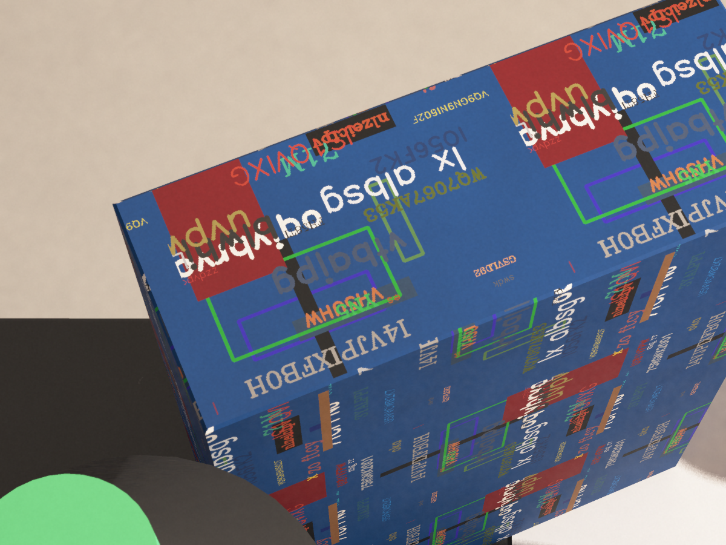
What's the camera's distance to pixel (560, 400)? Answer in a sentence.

In camera coordinates, pixel (560, 400) has a depth of 0.438 meters.

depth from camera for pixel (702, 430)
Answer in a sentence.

The z-distance from the camera to pixel (702, 430) is 0.576 meters.

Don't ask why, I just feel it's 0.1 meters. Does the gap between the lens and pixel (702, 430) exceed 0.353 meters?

yep

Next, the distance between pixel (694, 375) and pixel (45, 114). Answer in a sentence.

Taking depth into account, pixel (694, 375) and pixel (45, 114) are 1.341 meters apart.

